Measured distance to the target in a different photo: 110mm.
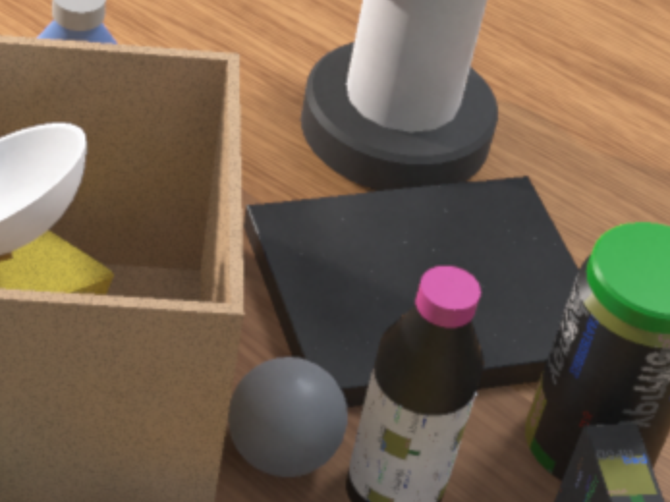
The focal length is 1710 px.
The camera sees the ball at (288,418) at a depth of 922mm.
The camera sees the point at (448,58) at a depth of 1109mm.
